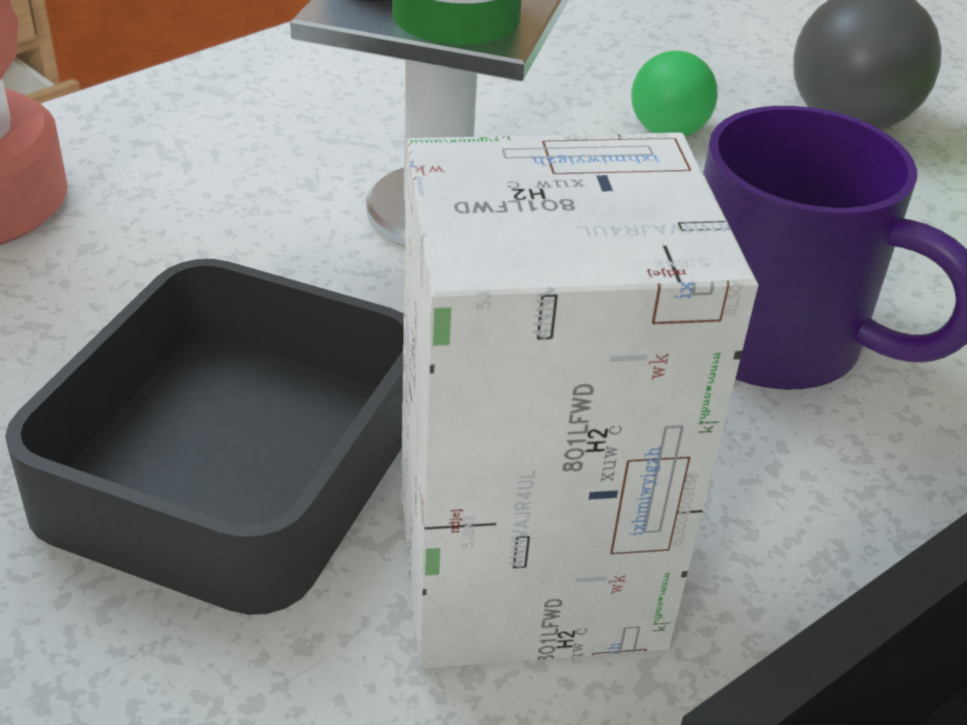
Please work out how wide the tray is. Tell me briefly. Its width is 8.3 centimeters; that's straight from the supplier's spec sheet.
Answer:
8.3 centimeters wide.
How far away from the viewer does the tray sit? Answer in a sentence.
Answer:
That's 32.4 centimeters.
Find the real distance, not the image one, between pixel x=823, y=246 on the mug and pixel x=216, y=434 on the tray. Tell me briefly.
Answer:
16.6 centimeters
